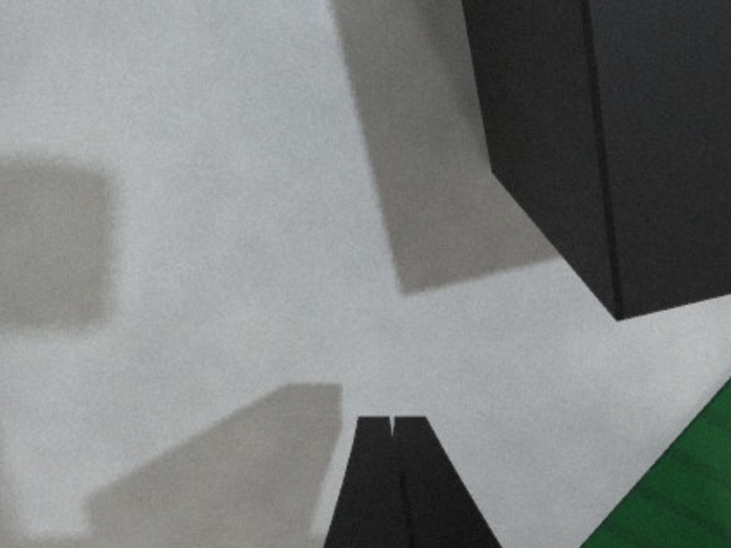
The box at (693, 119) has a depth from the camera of 9.1 centimetres.
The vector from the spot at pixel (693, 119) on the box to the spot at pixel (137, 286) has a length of 12.7 centimetres.
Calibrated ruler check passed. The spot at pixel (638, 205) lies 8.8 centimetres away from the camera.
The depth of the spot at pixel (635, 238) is 9 centimetres.
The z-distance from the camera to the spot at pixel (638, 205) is 8.8 centimetres.
